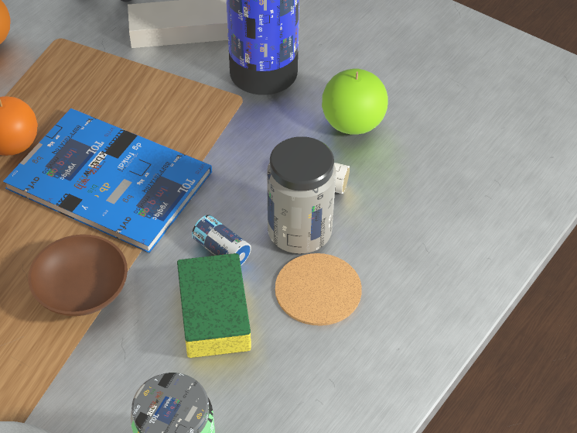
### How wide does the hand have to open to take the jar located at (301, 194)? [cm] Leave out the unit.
7

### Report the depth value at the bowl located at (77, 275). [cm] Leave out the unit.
113.4

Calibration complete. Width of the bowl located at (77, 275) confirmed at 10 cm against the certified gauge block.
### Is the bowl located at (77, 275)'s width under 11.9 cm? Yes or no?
Yes.

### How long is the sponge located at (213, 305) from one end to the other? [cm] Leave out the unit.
10.2

